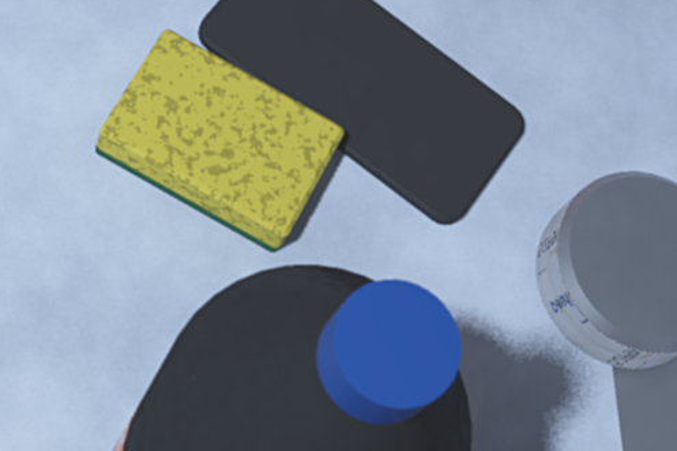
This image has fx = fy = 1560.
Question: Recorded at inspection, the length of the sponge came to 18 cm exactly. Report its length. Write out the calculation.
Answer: Real span = 18.0 cm, as given
No estimate is needed, so the answer is 18.0 cm.
